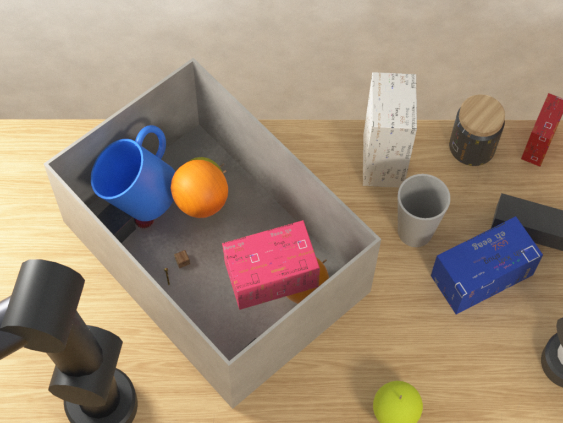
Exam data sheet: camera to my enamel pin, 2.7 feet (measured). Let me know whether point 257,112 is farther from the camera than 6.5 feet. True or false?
True
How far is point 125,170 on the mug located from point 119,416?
About 1.2 feet
